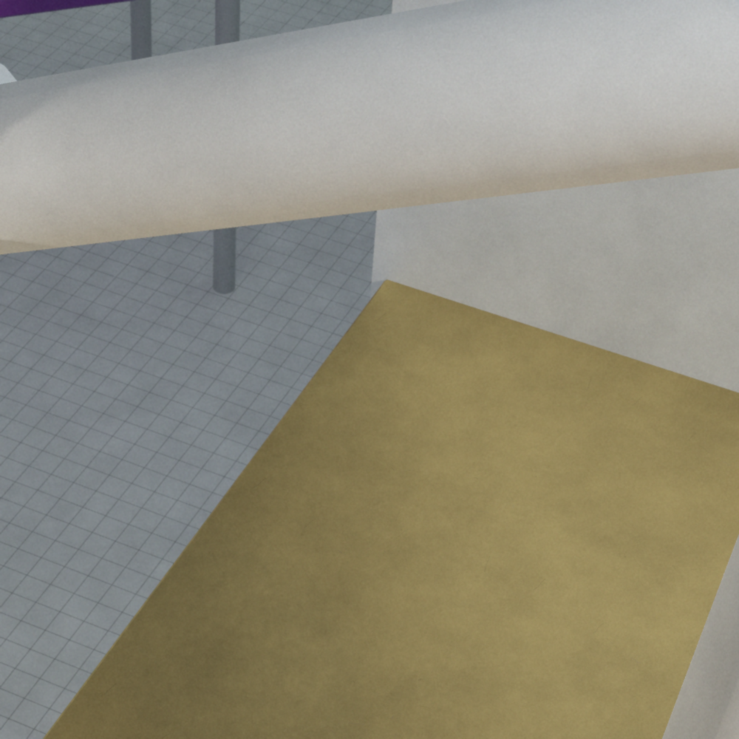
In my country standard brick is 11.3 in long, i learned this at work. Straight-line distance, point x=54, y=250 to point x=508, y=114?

76.7 in.

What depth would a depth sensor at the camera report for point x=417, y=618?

46.3 in.

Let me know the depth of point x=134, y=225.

26.7 in.

